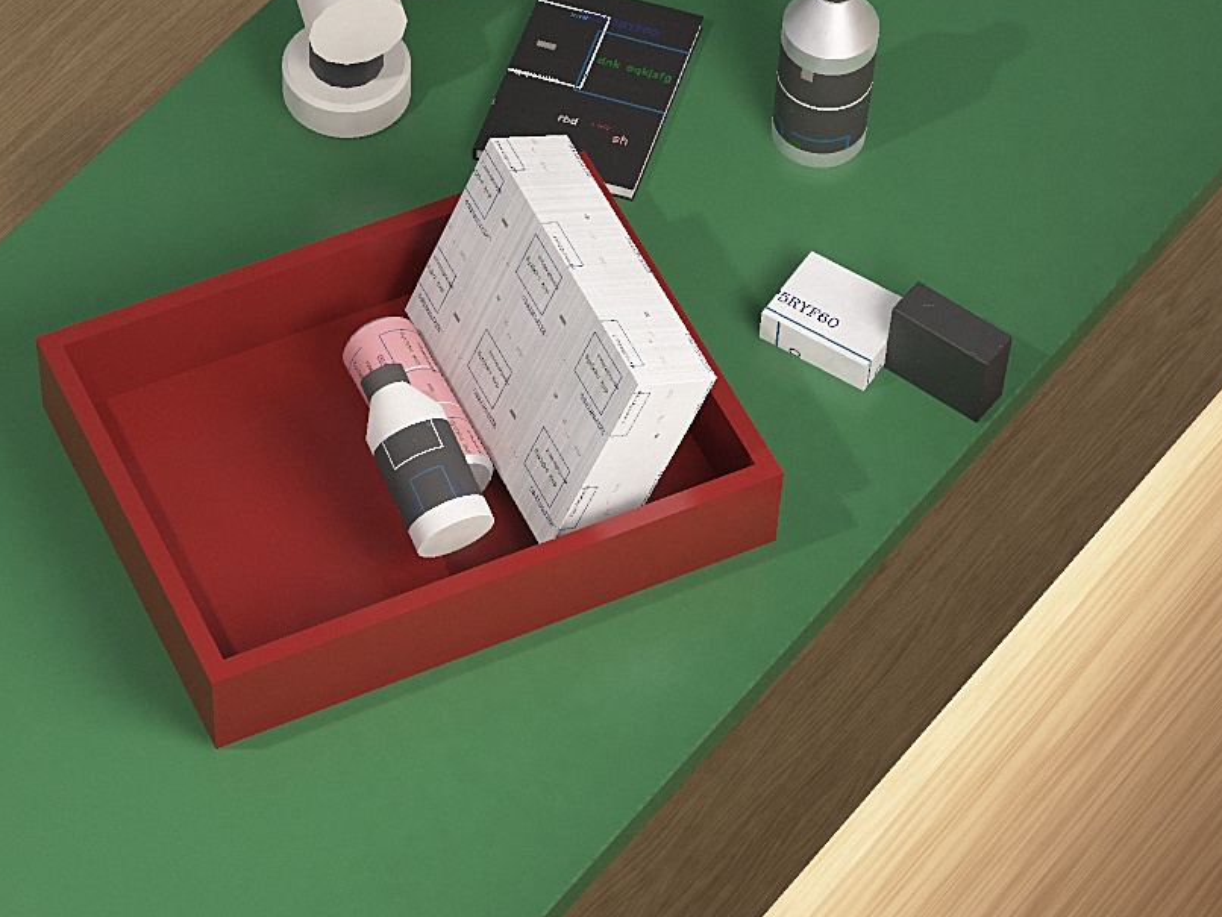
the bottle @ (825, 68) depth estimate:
299 centimetres.
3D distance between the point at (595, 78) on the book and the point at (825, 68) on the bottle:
19 centimetres.
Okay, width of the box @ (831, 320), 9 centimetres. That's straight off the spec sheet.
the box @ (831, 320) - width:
9 centimetres.
